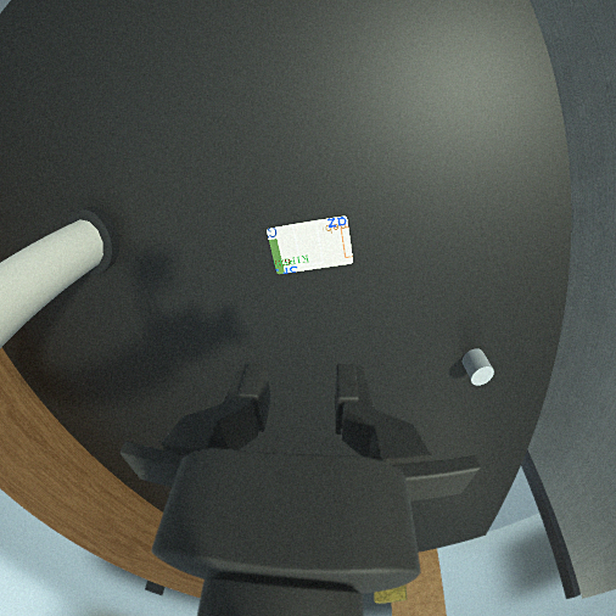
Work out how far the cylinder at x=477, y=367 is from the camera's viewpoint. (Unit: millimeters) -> 348 mm.
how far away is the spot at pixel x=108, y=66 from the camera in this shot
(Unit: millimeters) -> 214 mm.
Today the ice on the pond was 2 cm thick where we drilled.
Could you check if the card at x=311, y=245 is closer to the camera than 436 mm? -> Yes.
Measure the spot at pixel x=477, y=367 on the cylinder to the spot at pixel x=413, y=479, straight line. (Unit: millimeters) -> 331 mm.
